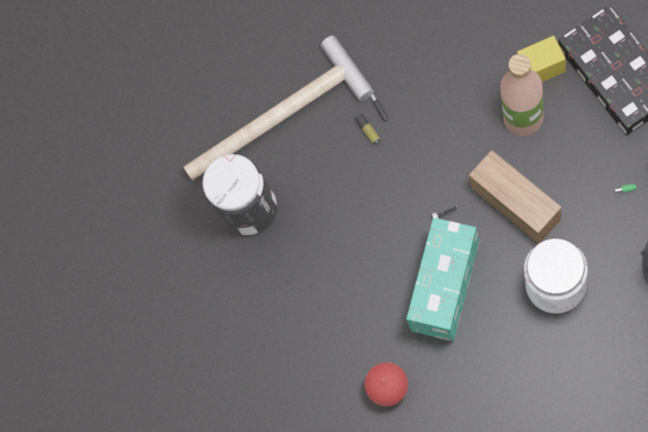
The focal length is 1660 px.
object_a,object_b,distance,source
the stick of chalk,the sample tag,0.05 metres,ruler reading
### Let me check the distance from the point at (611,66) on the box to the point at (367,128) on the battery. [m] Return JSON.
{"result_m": 0.38}

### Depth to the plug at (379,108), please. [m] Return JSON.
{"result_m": 2.55}

